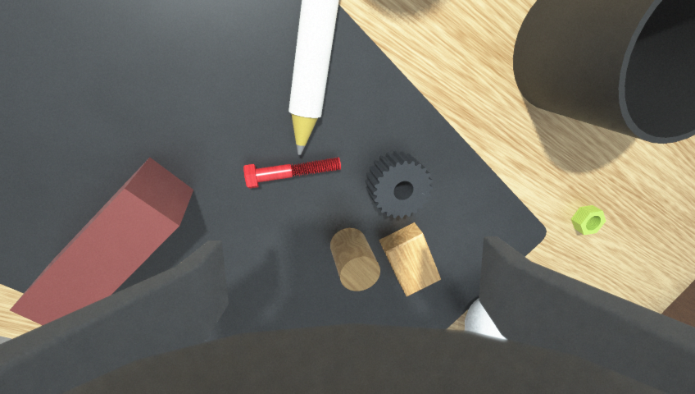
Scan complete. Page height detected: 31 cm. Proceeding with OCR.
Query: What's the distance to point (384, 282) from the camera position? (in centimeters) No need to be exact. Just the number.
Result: 28
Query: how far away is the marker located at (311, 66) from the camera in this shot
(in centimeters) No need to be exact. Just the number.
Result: 19
